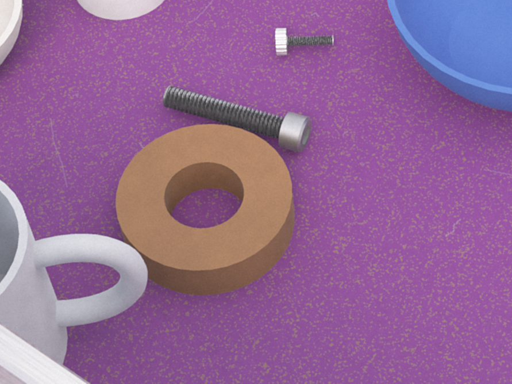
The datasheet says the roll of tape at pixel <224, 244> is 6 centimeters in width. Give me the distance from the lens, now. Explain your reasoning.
Actual size = 6.0 cm (your figure)
Edges: (120, 226), (291, 192)
Apparent size = √((291 − 120)² + (226 − 192)²) = 174 px
Focal length ≈ 1430 px
Depth = focal length × actual size / apparent size = 1430 × 6.0 / 174 = 49.3 cm
